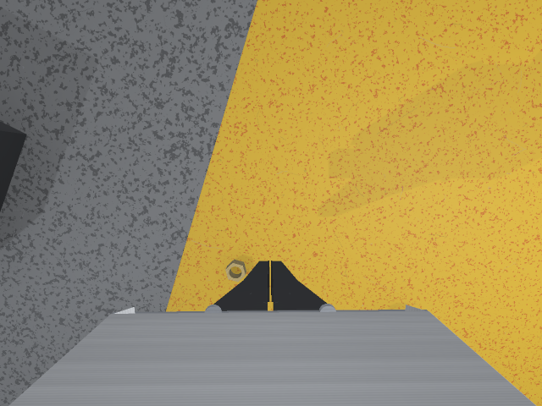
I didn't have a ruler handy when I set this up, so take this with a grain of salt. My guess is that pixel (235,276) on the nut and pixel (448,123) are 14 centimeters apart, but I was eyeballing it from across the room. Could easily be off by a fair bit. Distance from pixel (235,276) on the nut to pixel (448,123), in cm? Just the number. 18
